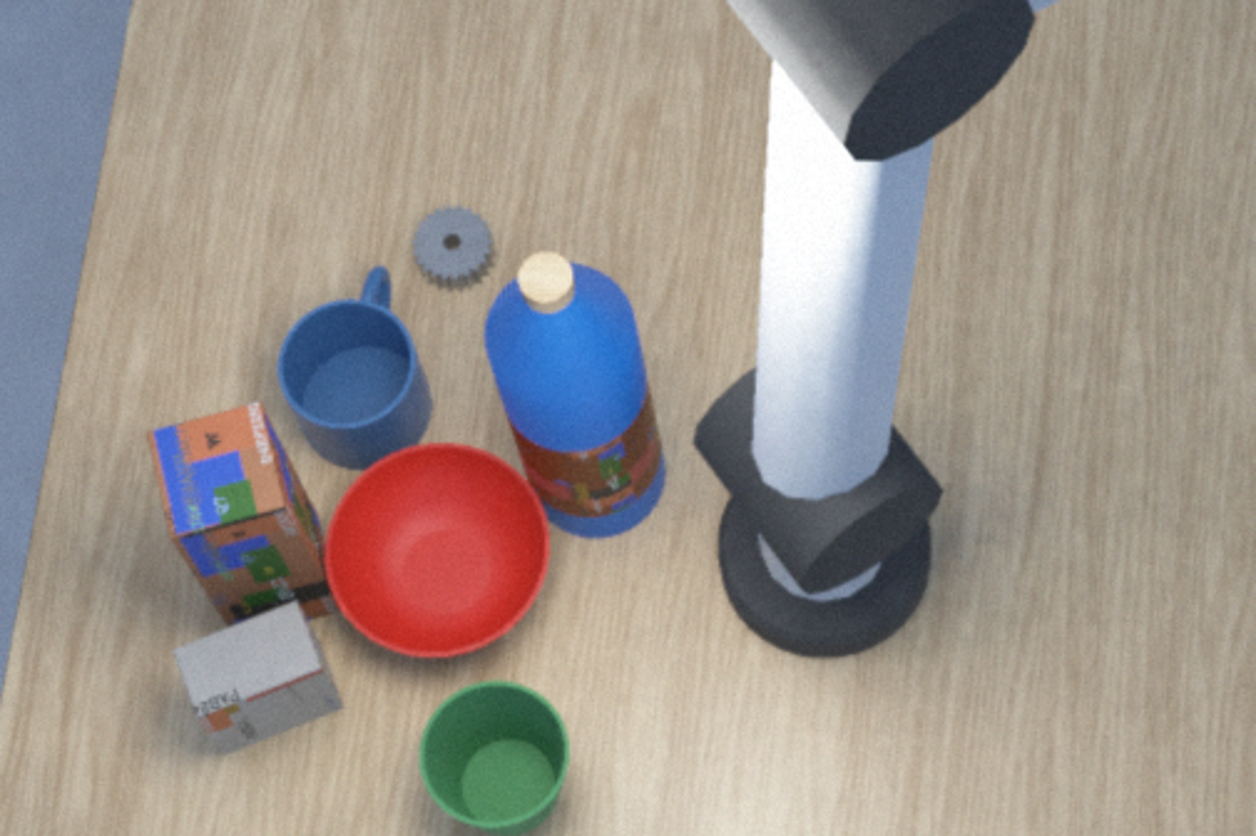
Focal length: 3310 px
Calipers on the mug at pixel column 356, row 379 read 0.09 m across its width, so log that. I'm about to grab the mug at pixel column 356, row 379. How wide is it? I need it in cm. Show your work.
Physical size ≈ 9.0 cm (from the question)
So the width is 9.0 cm.
